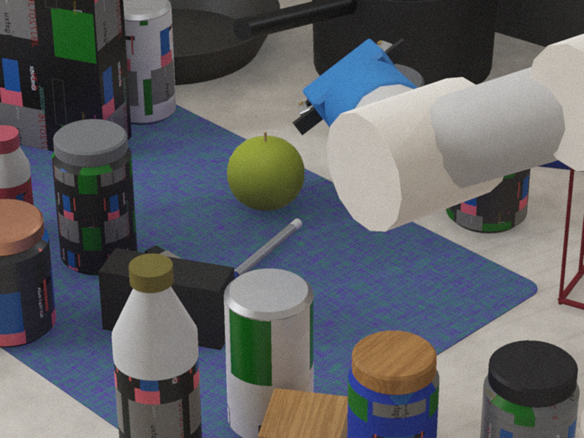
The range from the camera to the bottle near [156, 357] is 116.7 cm.
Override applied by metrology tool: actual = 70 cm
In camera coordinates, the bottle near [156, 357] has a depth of 70 cm.
